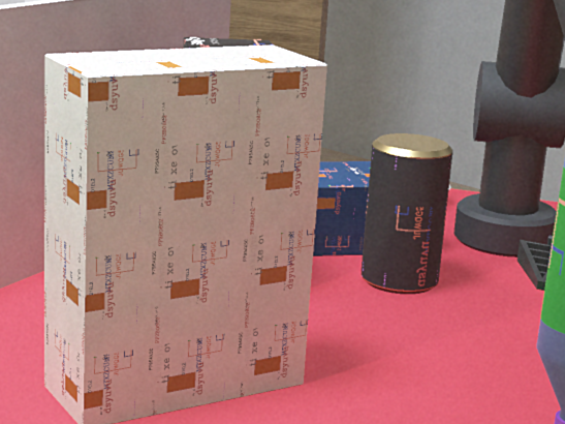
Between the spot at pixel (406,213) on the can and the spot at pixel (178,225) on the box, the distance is 0.29 meters.
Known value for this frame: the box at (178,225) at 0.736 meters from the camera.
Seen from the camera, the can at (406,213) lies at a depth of 0.976 meters.
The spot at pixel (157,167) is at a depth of 0.717 meters.
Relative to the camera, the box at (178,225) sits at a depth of 0.736 meters.
